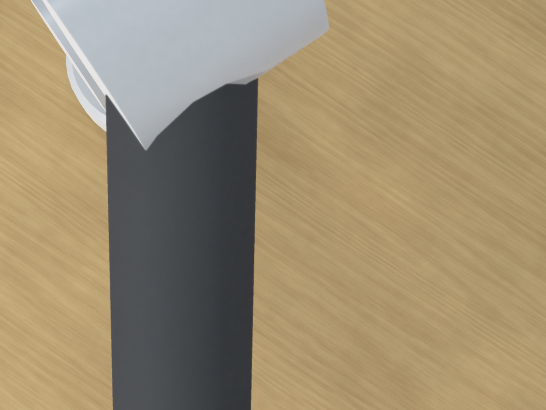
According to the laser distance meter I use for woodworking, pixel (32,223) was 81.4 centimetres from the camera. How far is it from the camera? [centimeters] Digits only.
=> 81.4
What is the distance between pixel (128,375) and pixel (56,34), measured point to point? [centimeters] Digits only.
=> 25
